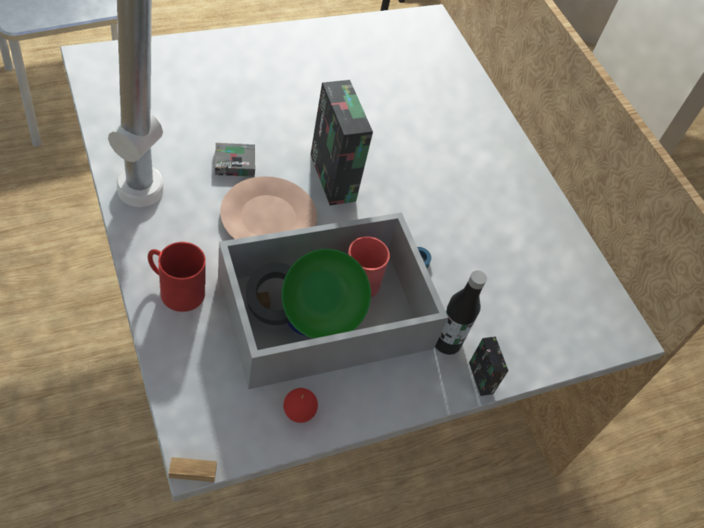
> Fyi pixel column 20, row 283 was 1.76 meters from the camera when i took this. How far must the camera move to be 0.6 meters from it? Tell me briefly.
That comes to 1.16 meters.
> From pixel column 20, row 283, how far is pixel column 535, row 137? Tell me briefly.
Straight line: 1.12 meters.
